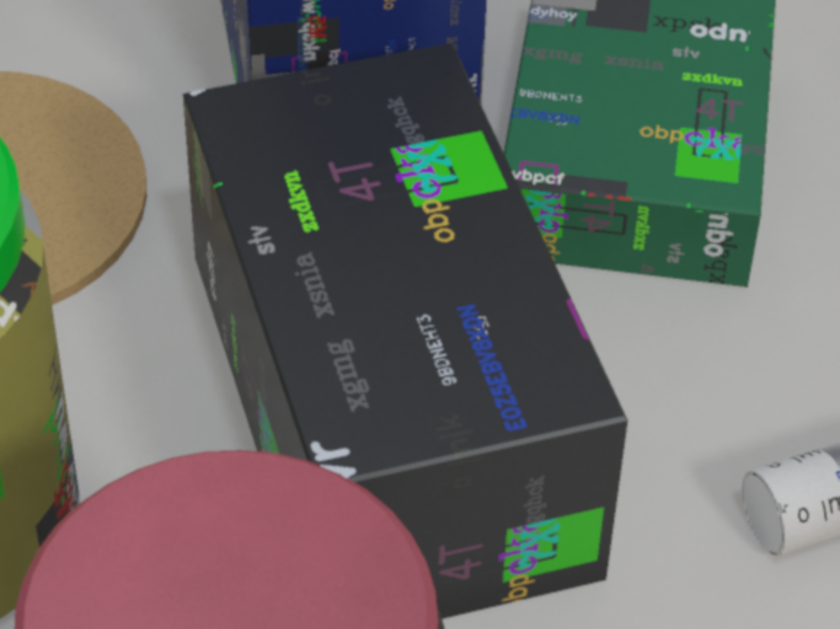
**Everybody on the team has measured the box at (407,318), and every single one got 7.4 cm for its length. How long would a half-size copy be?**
3.7 cm

